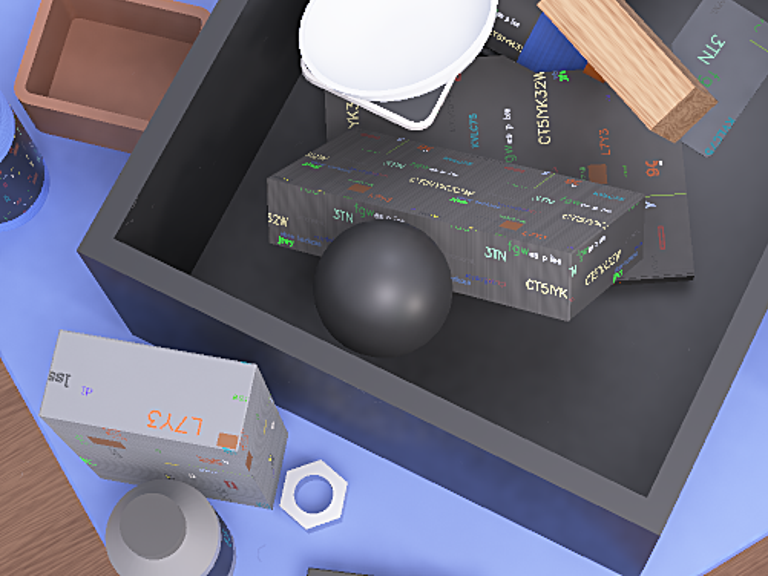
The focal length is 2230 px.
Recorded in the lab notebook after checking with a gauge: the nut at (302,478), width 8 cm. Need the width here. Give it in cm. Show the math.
Real size = 8.0 cm (from the question)
No estimate is needed, so the answer is 8.0 cm.
